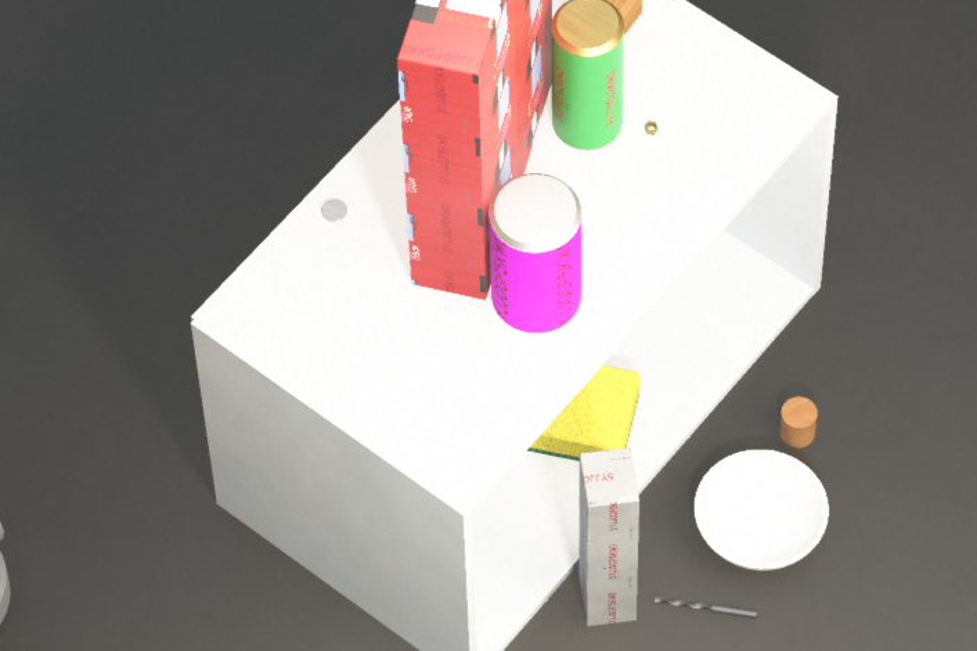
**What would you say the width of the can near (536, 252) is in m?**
0.06 metres

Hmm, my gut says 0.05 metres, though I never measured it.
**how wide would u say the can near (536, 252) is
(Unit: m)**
0.06 metres

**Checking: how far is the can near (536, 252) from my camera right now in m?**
3.03 metres

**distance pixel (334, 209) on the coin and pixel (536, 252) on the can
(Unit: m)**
0.22 metres

